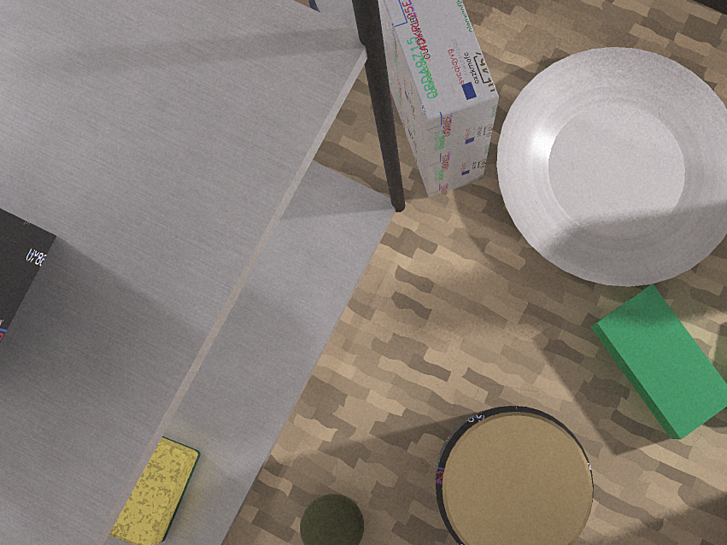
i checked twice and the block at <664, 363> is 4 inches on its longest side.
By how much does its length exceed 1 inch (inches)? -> 3 inches
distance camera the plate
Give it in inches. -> 29 inches
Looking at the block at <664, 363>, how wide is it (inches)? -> 2 inches
